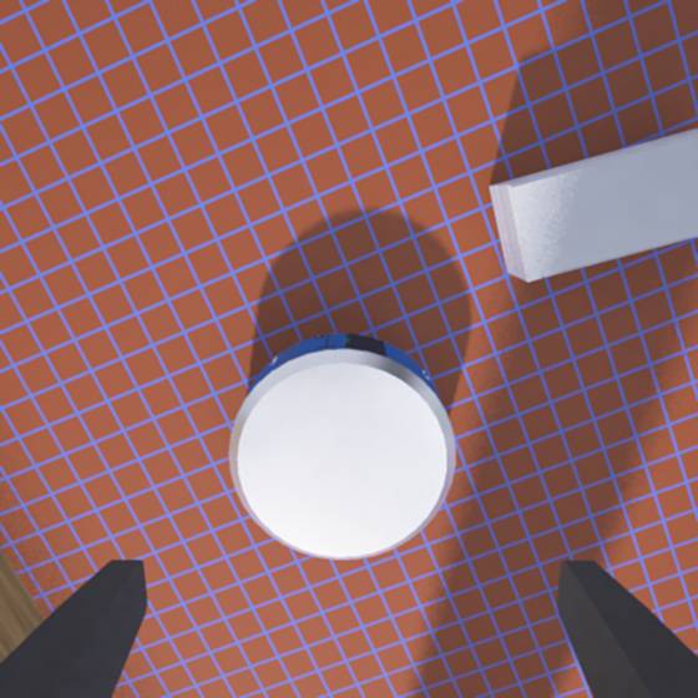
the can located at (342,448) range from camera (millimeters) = 223
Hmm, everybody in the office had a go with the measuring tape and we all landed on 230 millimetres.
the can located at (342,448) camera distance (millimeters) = 230
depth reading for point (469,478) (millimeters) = 272
